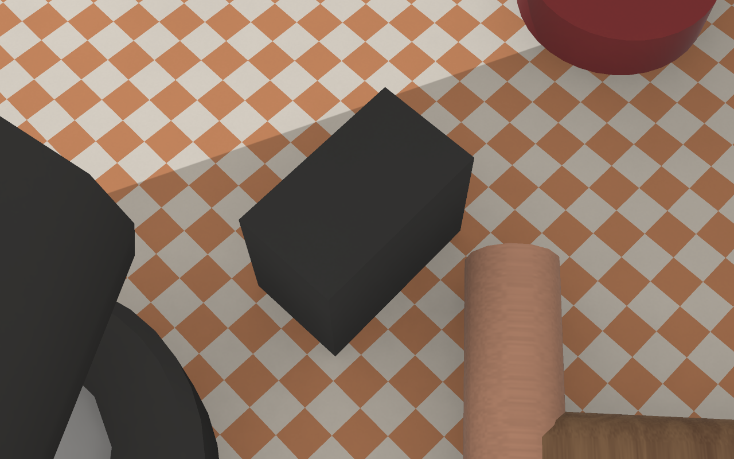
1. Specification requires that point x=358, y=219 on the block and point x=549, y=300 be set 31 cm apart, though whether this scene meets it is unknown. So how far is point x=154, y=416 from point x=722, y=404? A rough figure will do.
15 cm.
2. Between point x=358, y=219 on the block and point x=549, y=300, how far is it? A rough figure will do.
6 cm.
